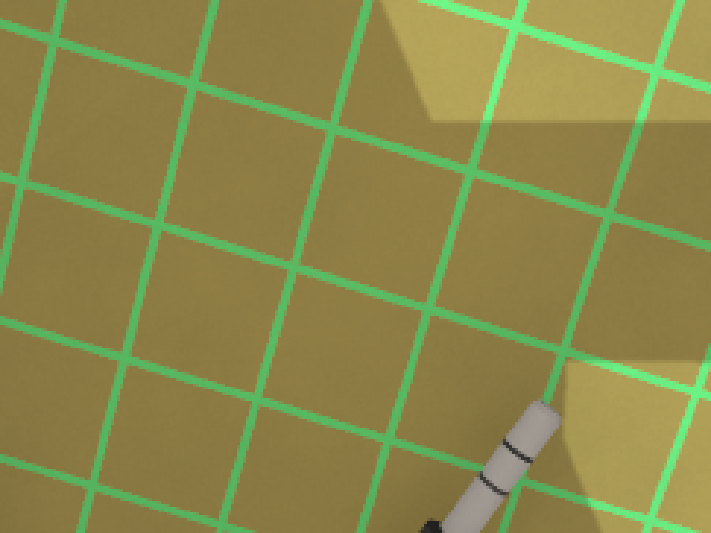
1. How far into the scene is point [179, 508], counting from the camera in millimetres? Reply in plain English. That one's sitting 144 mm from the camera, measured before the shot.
The depth of point [179, 508] is 144 mm.
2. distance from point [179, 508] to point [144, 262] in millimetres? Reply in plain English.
A string stretched from point [179, 508] to point [144, 262] would measure 35 mm.
